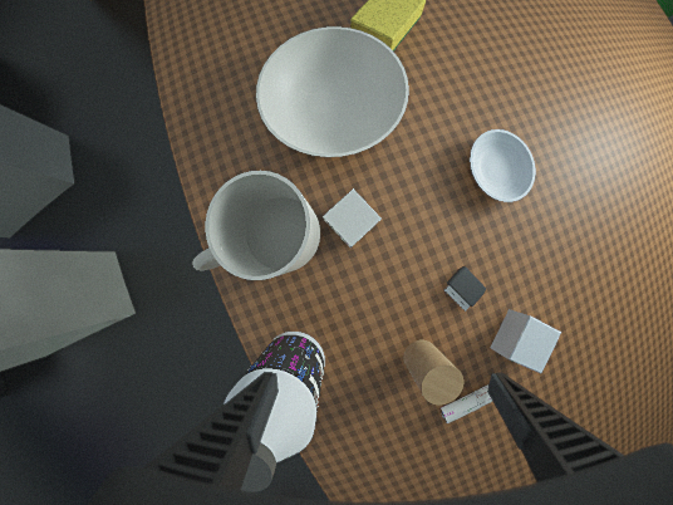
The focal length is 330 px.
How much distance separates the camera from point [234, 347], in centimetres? 121.5 centimeters
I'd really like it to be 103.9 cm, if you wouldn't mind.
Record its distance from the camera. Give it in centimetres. 121.5 centimeters
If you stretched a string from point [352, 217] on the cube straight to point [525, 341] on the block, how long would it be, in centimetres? 22.1 centimeters
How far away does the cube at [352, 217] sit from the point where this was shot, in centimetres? 31.4 centimeters
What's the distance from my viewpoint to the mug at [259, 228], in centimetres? 35.2 centimeters
